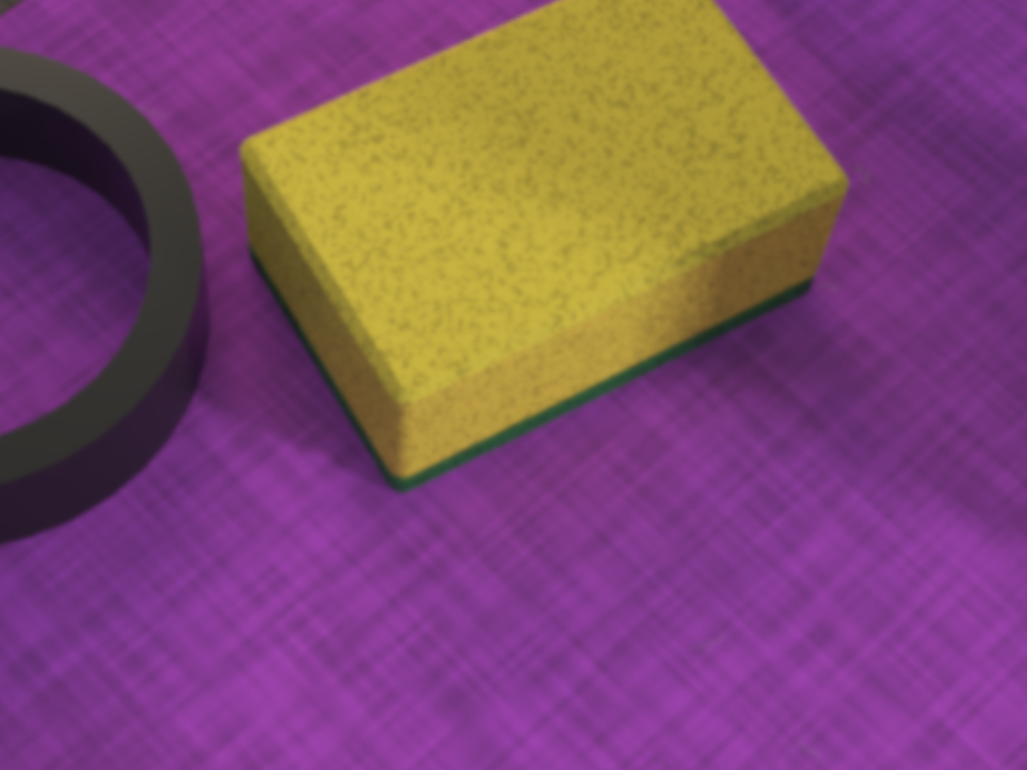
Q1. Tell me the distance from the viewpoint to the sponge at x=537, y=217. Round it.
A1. Its depth is about 38 cm.

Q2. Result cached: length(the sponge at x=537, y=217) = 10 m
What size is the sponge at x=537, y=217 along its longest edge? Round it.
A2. I think there's been a mix-up: it looks like 10 cm, not 10 m.

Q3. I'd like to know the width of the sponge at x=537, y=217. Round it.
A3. Something like 7 cm.

